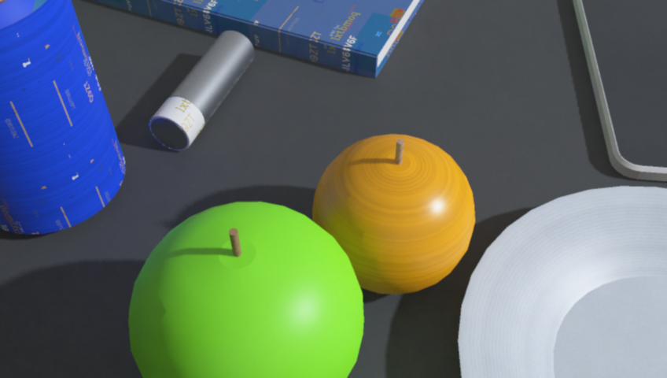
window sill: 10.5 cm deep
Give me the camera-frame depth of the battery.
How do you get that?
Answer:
Physical size ≈ 2.0 cm
Edge pixels: (186, 76), (219, 103)
Apparent size = √((219 - 186)² + (103 - 76)²) = 43 px
Focal length ≈ 670 px
Distance = focal length · physical size / apparent size = 670 · 2.0 / 43 = 31.2 cm
